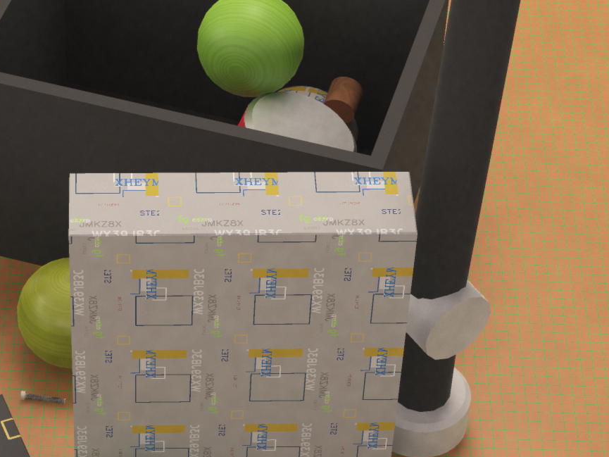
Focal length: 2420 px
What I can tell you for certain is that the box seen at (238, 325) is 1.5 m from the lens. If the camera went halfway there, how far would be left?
0.75 m

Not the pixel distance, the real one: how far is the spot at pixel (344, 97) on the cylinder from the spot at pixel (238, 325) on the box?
Roughly 0.34 m

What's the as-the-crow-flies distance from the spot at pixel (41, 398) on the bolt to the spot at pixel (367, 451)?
Roughly 0.25 m

